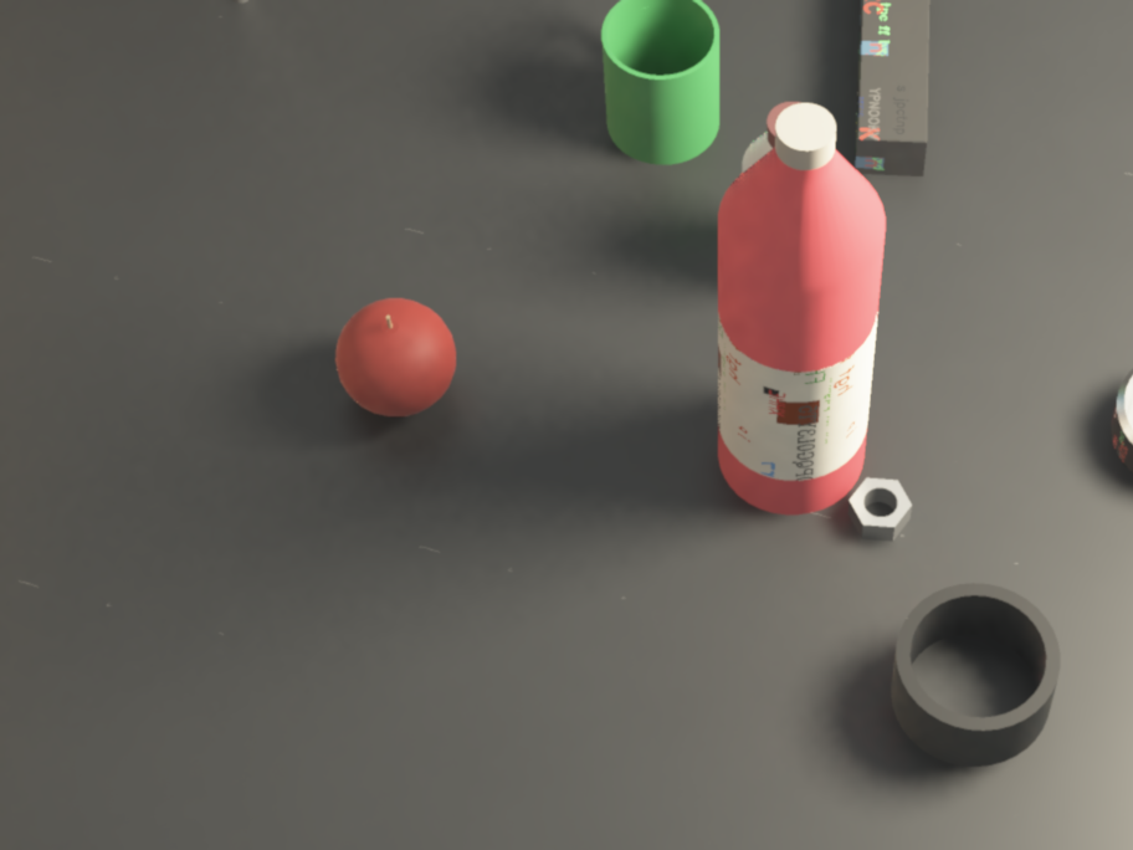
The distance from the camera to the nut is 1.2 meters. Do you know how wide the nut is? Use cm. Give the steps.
Depth ≈ 120.0 cm (as stated)
Edge pixels: (849, 509), (911, 509)
Span in pixels = 911 − 849 = 62 px
Focal length ≈ 2570 px
True span = depth × span in pixels ÷ focal length = 120.0 × 62 ÷ 2570 = 2.9 cm
